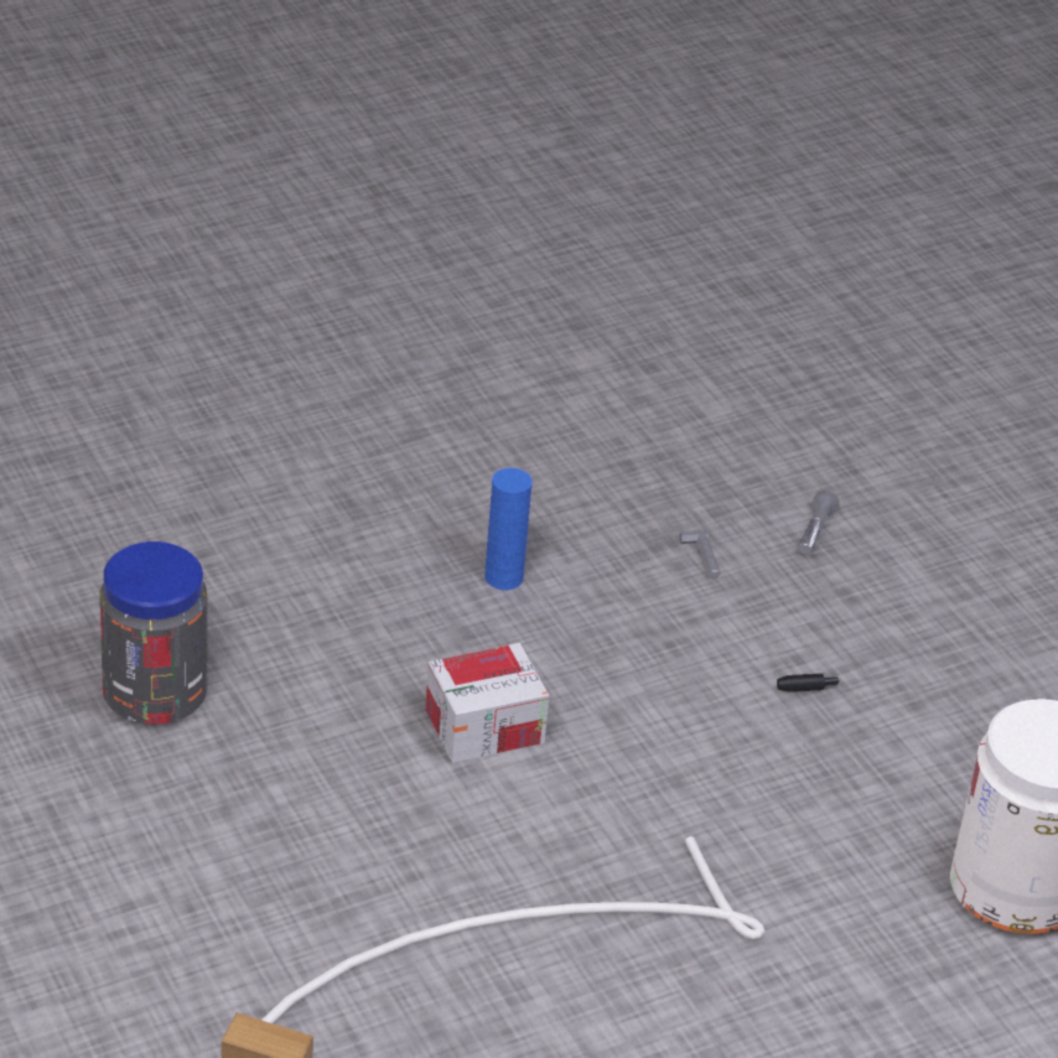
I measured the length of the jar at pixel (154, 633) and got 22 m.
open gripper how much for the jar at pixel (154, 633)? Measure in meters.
About 0.07 m.
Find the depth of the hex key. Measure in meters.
I'd estimate 2.19 m.
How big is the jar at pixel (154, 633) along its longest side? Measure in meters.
It looks closer to 0.12 m, so I'd double-check that 22 m.
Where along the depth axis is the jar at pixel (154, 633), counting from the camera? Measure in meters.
The camera is 1.99 m from the jar at pixel (154, 633).
